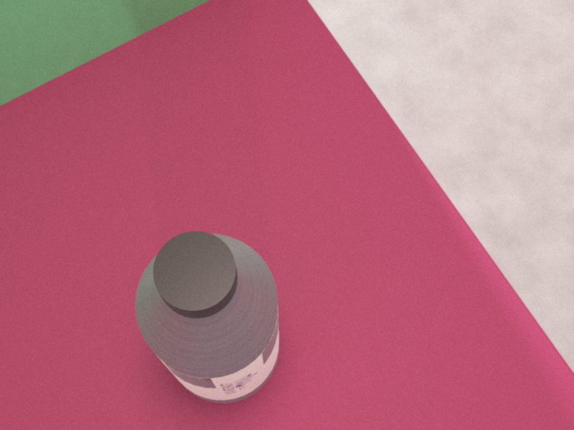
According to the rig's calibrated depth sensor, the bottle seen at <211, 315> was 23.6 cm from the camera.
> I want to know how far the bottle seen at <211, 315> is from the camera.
That's given as 23.6 cm.
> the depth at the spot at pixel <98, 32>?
Depth: 38 cm.
